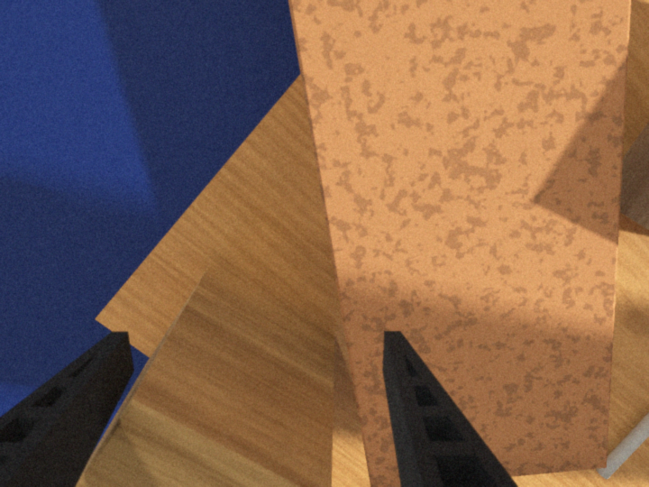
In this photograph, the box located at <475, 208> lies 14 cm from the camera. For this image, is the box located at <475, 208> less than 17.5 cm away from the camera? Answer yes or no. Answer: yes
